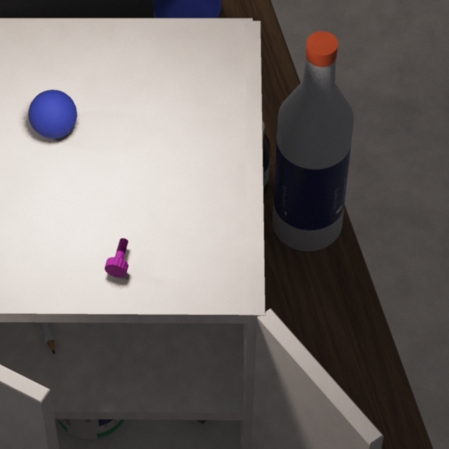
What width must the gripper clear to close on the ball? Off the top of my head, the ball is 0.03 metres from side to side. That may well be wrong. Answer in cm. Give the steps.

Depth ≈ 152.2 cm
Endpoints: (28, 114), (76, 114)
Size in the image = 76 − 28 = 48 px
Focal length ≈ 1760 px
Actual size = depth × size in the image / focal length = 152.2 × 48 / 1760 = 4.2 cm
